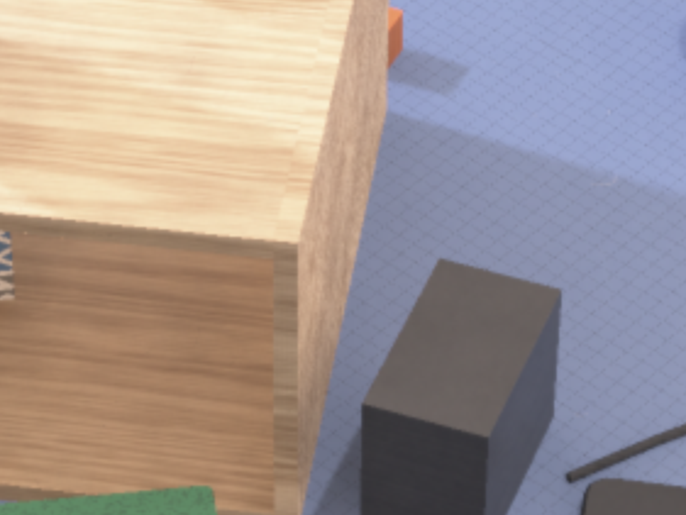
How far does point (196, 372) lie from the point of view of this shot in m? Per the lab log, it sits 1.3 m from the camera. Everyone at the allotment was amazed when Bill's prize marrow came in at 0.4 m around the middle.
1.3 m

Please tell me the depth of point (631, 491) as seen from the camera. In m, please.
1.26 m

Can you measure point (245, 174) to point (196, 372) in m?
0.13 m

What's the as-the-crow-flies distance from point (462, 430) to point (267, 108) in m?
0.12 m

